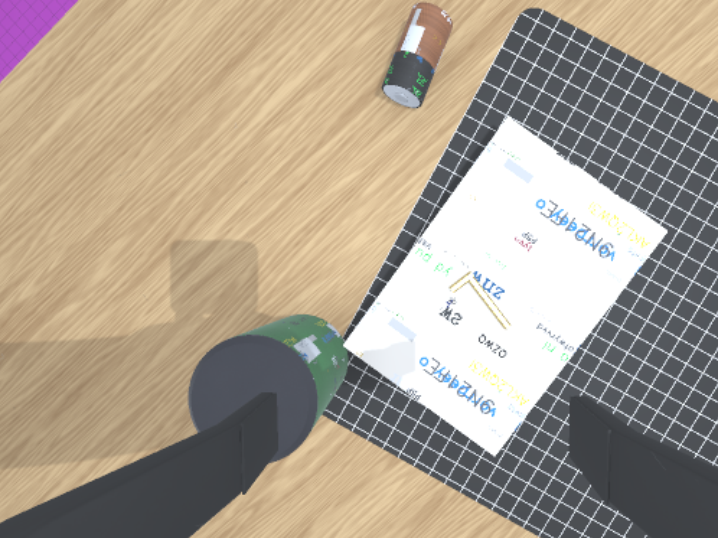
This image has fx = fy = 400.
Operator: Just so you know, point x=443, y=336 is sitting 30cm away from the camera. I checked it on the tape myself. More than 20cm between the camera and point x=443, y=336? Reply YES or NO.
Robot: YES
